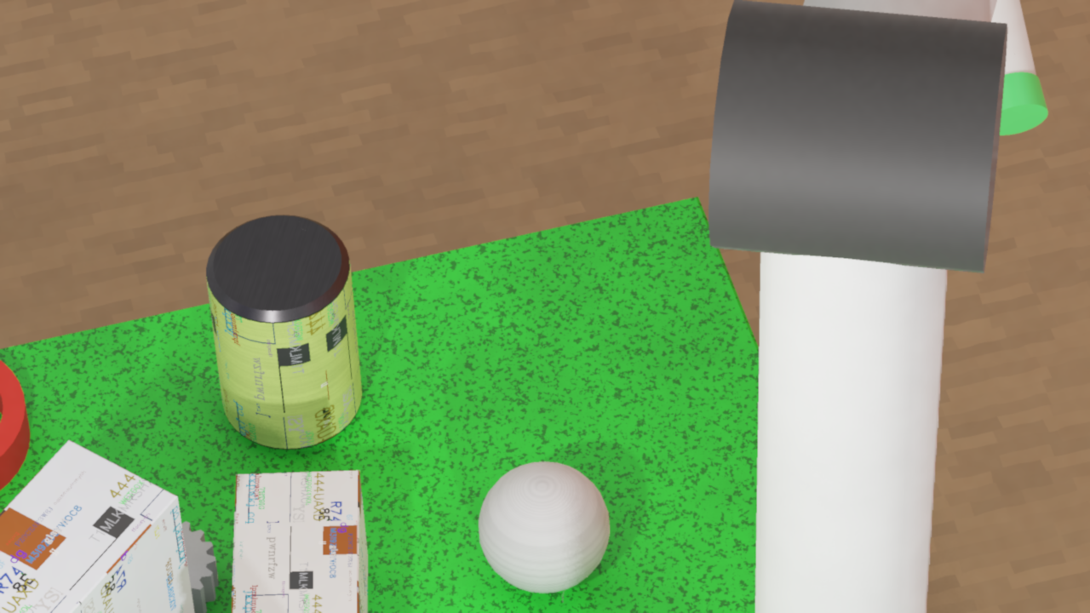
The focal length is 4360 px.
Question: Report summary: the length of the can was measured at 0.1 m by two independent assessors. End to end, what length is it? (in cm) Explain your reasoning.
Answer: Physical span ≈ 10.0 cm (from the question)
There's nothing to calculate: the length is 10.0 cm.
